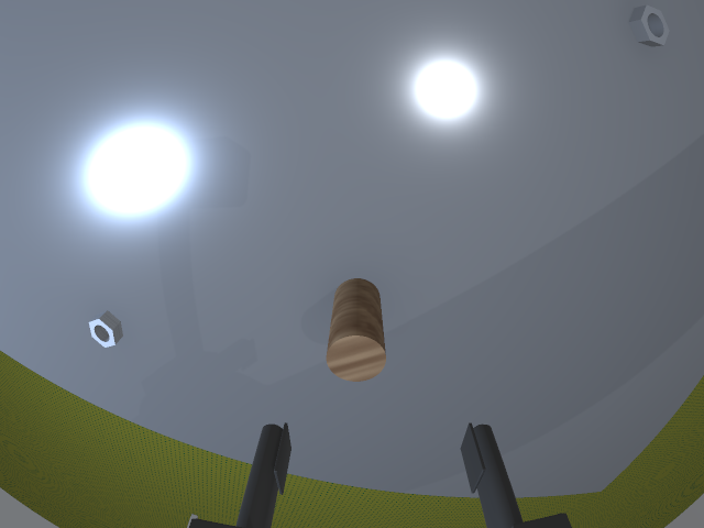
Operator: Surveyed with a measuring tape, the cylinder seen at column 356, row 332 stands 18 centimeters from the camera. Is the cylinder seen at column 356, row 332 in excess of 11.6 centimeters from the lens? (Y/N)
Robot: Y
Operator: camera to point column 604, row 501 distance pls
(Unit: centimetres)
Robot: Approximately 160.1 centimeters
